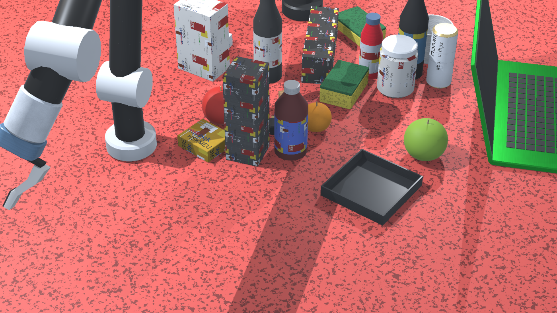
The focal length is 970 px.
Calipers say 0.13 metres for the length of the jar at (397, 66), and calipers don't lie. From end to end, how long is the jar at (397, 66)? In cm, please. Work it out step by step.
Real size: about 13.0 cm (from the question)
There's nothing to calculate: the length is 13.0 cm.
